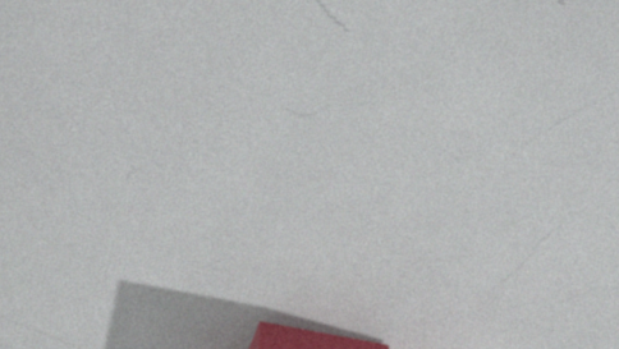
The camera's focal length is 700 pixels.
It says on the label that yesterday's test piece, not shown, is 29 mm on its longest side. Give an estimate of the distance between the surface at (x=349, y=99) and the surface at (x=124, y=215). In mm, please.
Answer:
67 mm.
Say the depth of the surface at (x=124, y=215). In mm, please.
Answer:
183 mm.
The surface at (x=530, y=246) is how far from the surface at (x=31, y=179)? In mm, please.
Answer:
134 mm.
